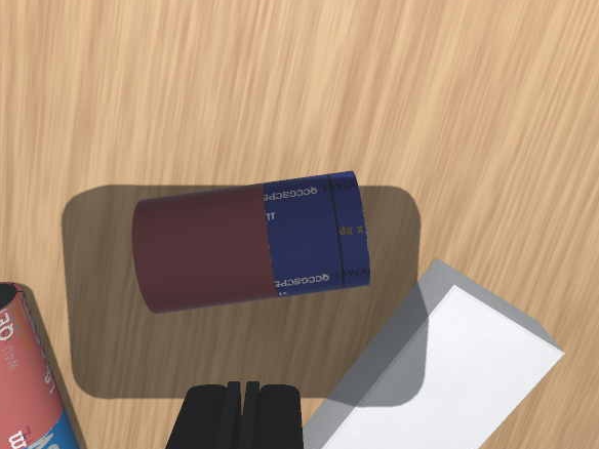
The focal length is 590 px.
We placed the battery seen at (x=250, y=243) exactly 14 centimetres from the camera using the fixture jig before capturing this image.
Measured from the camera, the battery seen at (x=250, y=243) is 14 centimetres away.
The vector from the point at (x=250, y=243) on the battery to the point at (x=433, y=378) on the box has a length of 6.7 centimetres.
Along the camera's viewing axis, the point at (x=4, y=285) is 16.8 centimetres out.
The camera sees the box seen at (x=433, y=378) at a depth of 16.6 centimetres.
